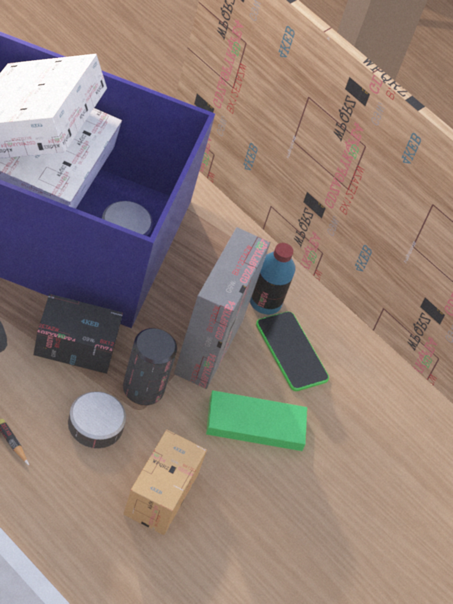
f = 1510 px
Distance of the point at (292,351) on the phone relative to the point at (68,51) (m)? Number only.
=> 1.81
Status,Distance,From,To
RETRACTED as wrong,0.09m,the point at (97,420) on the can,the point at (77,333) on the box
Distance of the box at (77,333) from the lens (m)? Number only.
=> 2.31
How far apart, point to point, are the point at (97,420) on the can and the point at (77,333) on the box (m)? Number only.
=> 0.14
